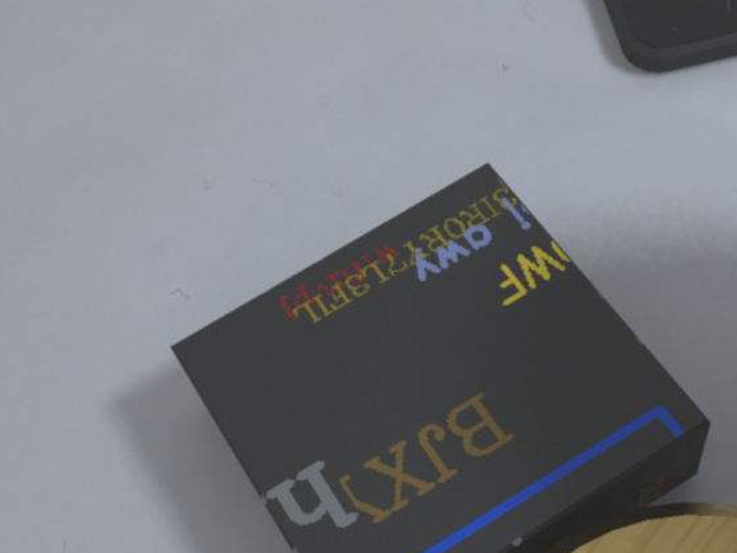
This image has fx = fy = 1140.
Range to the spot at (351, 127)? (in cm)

30.1

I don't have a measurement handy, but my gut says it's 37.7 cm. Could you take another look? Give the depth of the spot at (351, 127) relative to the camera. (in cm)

30.1

